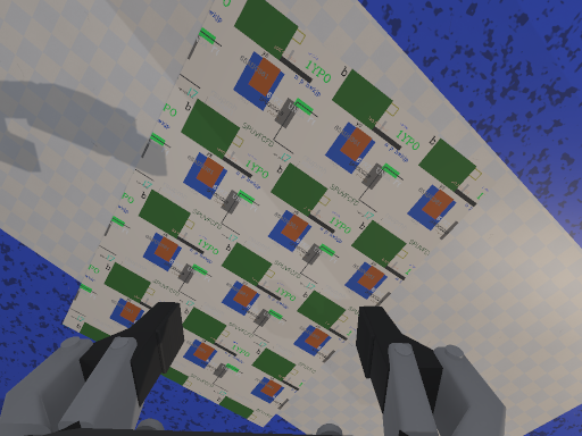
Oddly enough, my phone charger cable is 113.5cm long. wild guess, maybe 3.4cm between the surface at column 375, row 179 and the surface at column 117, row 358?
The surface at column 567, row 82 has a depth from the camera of 15.3cm.
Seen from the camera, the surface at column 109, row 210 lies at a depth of 19.1cm.
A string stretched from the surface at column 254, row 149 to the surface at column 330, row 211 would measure 6.8cm.
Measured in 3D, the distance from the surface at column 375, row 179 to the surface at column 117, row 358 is 16.2cm.
